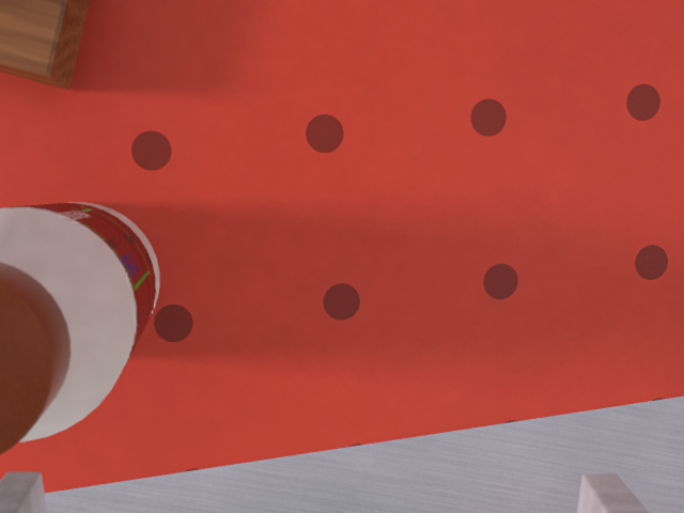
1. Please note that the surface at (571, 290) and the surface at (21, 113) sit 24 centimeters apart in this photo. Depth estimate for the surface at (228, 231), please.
approx. 27.7 centimeters
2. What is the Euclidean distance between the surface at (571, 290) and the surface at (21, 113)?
24 centimeters
